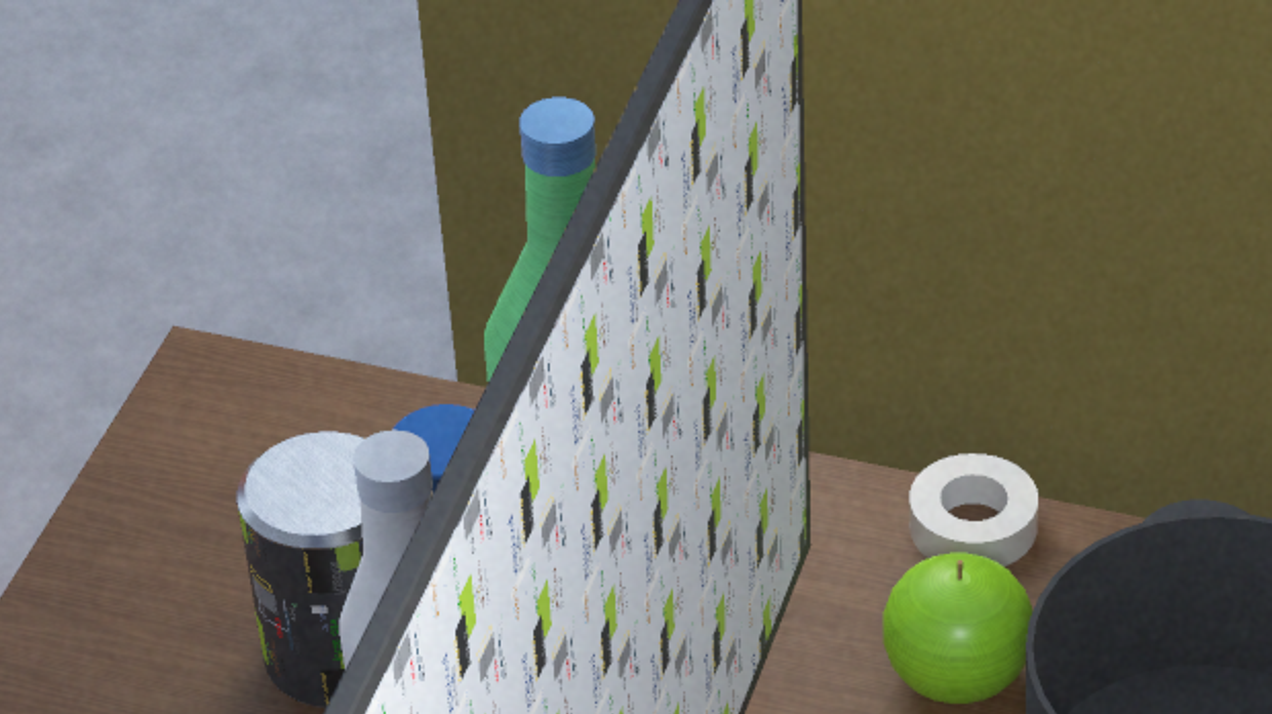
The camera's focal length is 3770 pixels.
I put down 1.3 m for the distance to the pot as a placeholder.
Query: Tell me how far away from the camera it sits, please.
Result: Roughly 1.7 m
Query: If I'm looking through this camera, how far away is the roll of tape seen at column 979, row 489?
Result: Roughly 1.8 m
